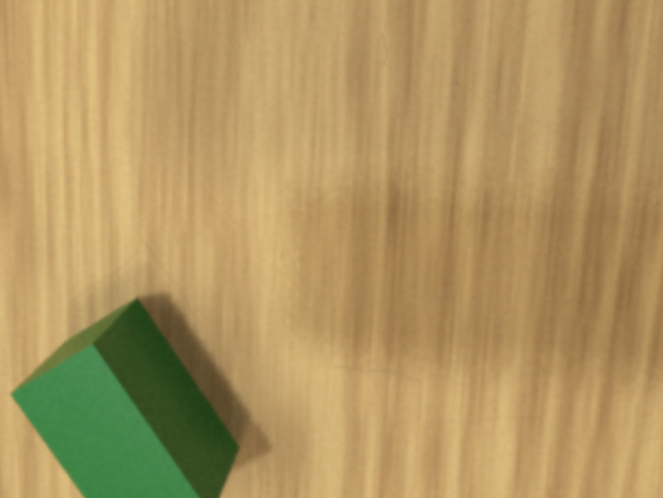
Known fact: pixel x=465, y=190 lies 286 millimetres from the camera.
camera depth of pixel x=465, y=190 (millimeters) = 286
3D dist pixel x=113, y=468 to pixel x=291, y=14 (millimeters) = 144
